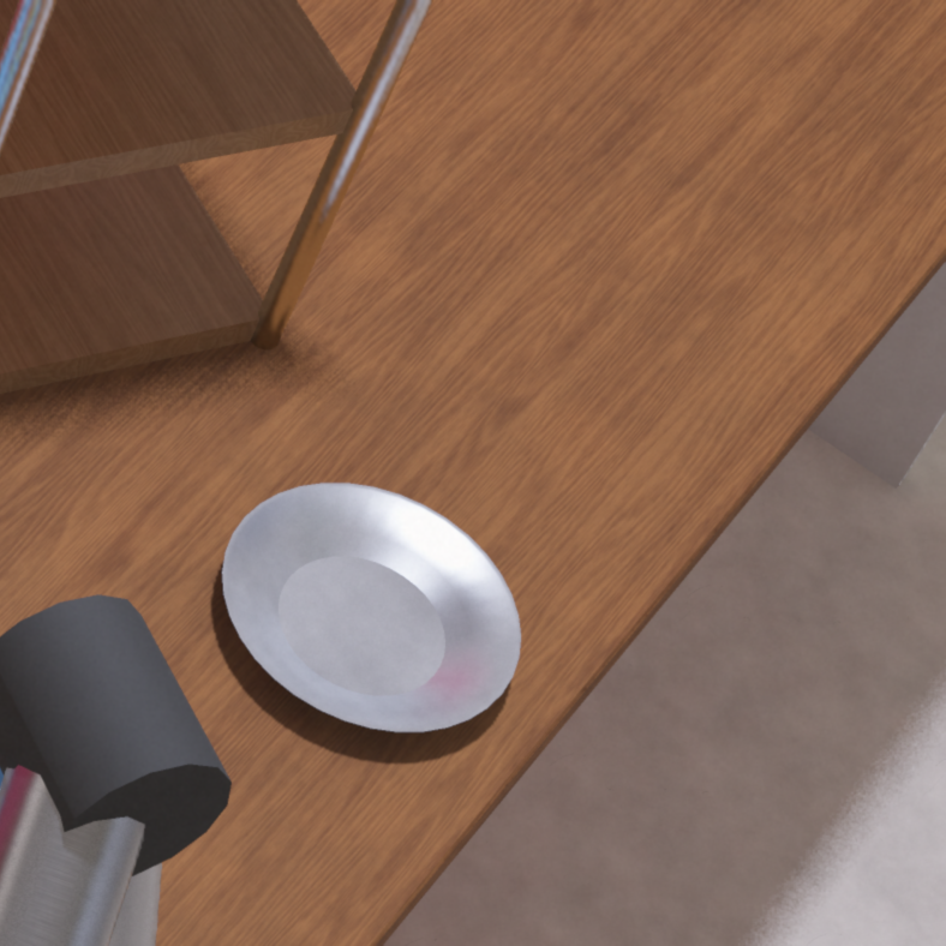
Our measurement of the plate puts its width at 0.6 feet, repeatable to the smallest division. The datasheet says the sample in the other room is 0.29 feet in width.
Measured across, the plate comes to 0.6 feet.
